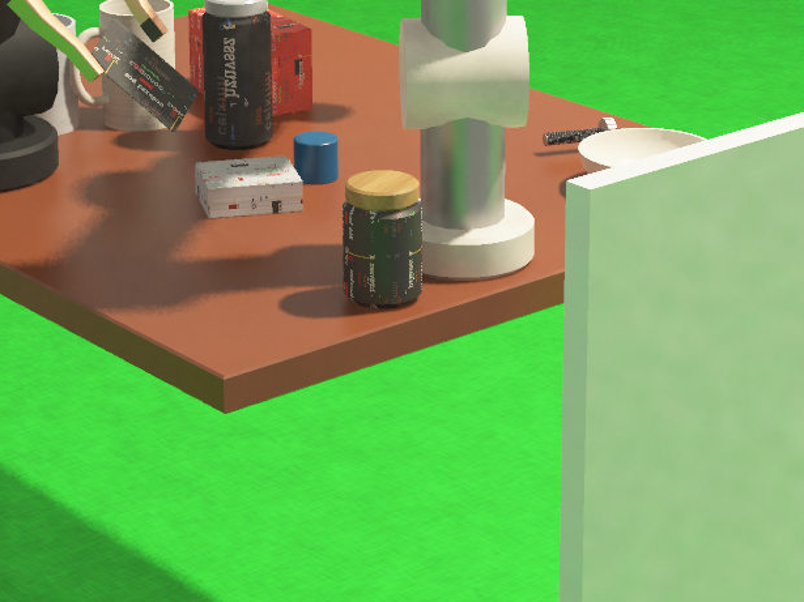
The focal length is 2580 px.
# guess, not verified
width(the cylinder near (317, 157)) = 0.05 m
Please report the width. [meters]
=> Approximately 0.04 m.
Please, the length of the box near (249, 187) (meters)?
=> Probably 0.09 m.
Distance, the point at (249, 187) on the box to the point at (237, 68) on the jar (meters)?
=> About 0.18 m, straight-line.
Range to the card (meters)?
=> 1.94 m or so.
